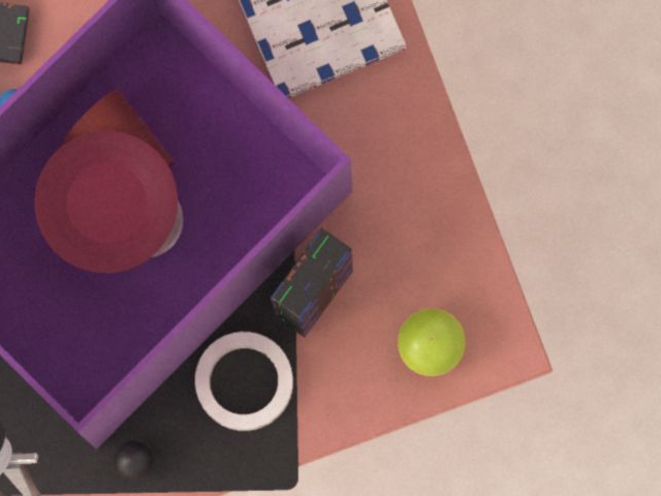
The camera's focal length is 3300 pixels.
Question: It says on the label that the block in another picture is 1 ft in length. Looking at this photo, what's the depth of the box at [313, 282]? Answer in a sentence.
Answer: The box at [313, 282] has a depth from the camera of 11.4 ft.

